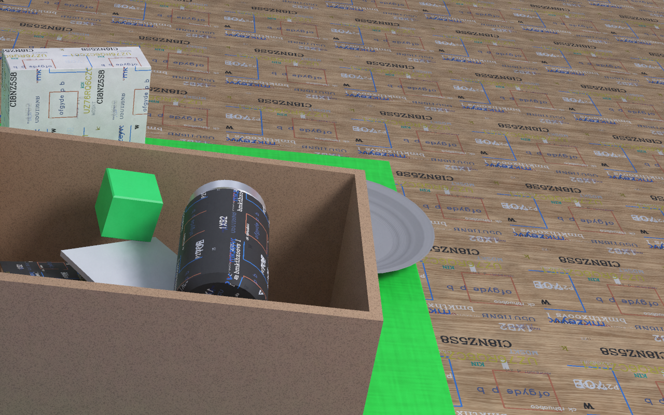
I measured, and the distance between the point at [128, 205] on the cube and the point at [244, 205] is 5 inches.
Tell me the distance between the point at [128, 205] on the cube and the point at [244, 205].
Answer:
You said it's 5 inches.
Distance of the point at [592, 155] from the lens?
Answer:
137 inches.
